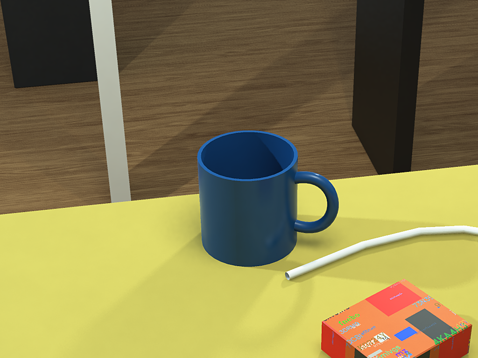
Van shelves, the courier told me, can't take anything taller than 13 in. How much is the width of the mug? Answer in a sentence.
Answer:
My estimate is 4.5 in.
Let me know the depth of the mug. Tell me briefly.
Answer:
About 31.2 in.
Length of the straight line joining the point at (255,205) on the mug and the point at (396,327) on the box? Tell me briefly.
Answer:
Straight line: 6.2 in.
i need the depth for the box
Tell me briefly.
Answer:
Somewhere near 28 in.
